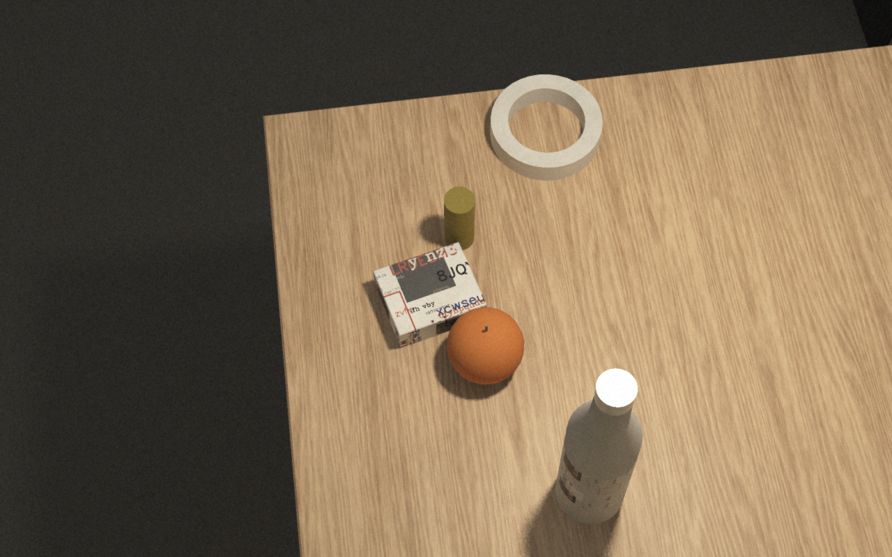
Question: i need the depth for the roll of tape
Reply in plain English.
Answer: Seen from the camera, the roll of tape lies at a depth of 1383 mm.

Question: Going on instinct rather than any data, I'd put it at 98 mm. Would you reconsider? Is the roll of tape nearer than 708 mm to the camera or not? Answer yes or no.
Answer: no

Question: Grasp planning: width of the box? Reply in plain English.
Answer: Edge to edge, the box spans 87 mm.

